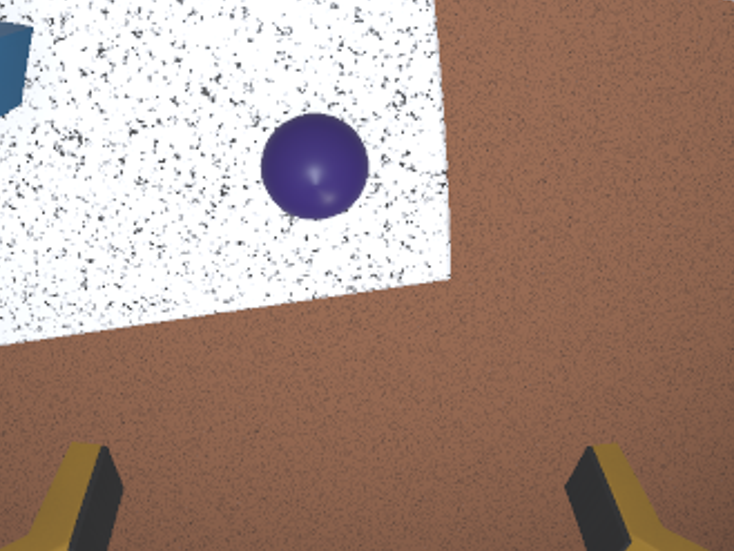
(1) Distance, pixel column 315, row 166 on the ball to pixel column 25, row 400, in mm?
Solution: 1277 millimetres
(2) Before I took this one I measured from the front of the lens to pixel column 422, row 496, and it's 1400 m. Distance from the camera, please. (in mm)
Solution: That 1400 m doesn't fit this picture. I'd estimate 1425 millimetres.
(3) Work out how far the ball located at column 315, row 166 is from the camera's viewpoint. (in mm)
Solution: 173 millimetres
